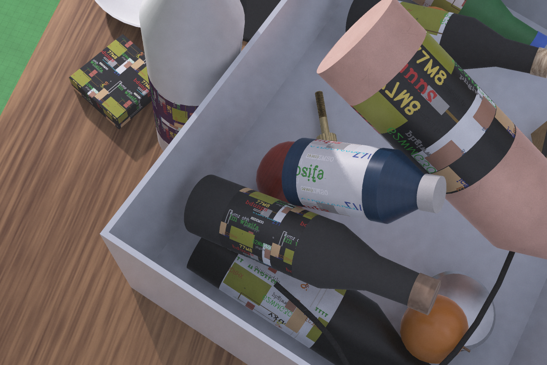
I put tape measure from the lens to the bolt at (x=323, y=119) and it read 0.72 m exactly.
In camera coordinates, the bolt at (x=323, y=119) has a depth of 0.72 m.
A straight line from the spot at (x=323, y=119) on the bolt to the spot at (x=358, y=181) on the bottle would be 0.25 m long.
